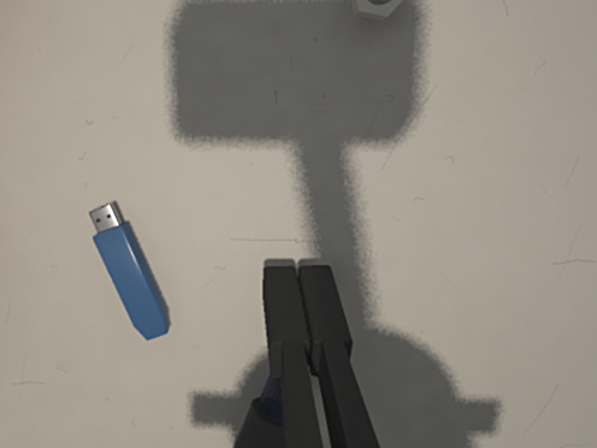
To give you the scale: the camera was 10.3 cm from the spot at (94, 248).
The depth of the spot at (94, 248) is 10.3 cm.
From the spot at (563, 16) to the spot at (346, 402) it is 8.1 cm.
